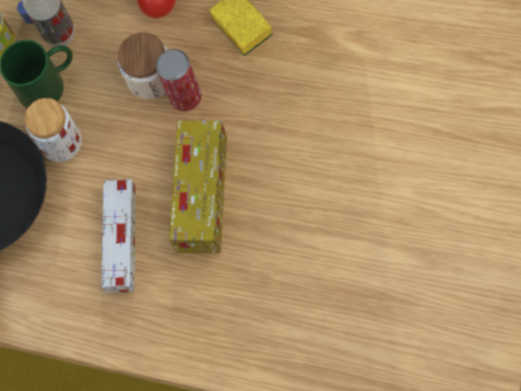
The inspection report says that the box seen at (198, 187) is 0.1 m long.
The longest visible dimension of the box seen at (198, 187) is 0.1 m.
